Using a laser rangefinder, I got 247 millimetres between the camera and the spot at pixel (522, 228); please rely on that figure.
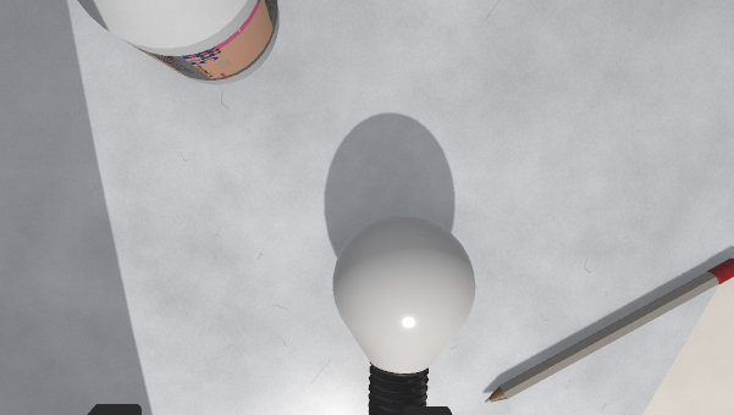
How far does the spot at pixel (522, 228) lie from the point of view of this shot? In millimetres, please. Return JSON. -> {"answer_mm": 247}
